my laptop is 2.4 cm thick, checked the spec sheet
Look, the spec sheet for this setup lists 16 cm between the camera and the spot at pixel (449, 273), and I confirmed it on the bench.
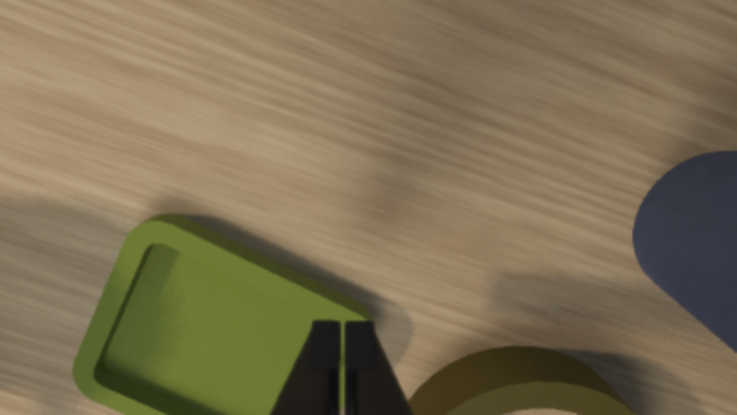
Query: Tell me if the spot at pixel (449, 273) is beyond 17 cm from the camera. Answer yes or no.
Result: No.
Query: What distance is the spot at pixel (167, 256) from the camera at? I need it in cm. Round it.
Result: 15 cm.
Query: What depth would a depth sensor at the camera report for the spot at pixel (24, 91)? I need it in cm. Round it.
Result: 14 cm.
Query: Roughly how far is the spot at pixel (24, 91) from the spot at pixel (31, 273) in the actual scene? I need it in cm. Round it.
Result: 6 cm.
